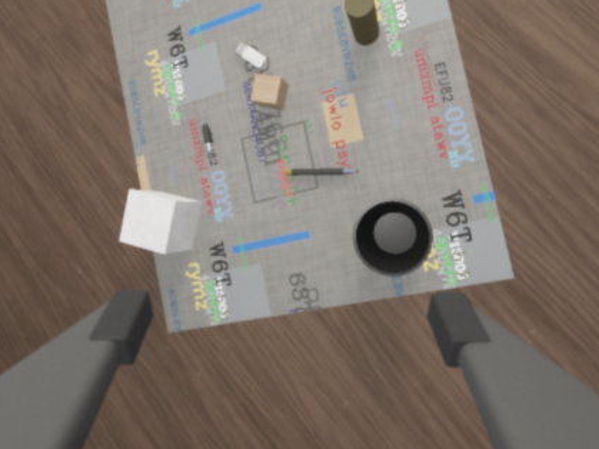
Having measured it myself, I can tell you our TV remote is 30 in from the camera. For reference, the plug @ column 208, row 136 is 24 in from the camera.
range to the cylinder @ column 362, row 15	19 in
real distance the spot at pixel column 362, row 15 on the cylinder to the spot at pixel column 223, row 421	23 in
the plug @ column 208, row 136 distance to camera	24 in
